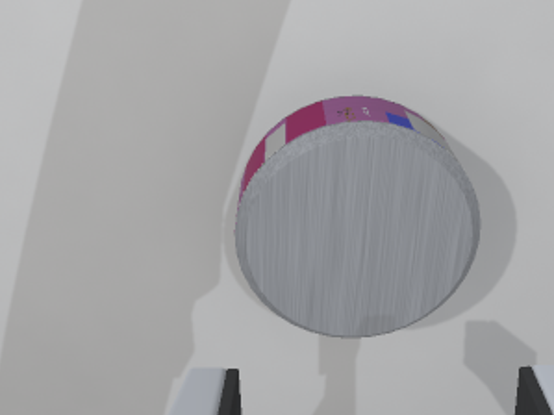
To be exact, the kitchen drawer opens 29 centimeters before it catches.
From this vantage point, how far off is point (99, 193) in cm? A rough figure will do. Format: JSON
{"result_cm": 25}

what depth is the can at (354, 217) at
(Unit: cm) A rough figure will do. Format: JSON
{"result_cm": 22}

